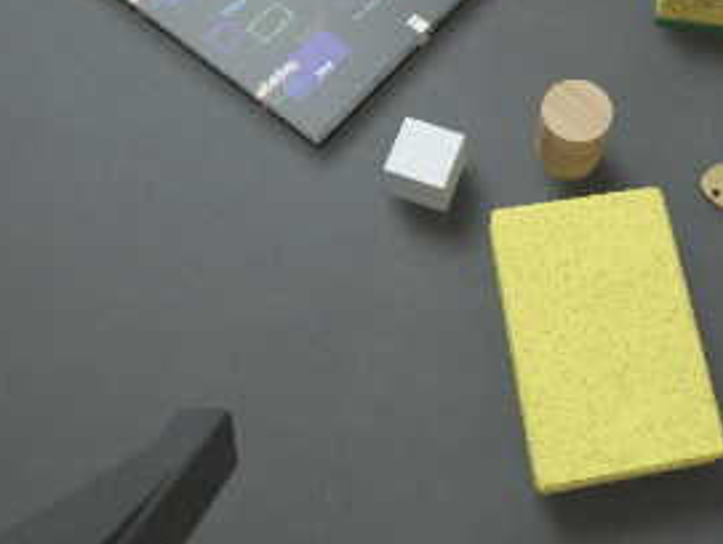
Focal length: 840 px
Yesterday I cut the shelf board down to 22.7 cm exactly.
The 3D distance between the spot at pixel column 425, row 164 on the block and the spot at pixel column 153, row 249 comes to 12 cm.
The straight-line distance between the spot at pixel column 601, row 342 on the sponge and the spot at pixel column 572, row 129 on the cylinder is 8.8 cm.
